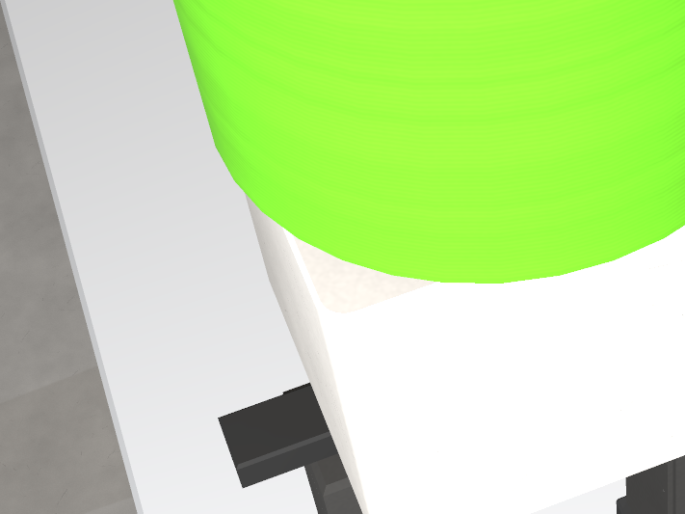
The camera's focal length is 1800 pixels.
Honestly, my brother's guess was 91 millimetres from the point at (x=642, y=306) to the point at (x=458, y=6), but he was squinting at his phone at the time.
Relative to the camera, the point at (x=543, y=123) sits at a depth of 182 millimetres.
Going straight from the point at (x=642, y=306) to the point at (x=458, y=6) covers 66 millimetres.
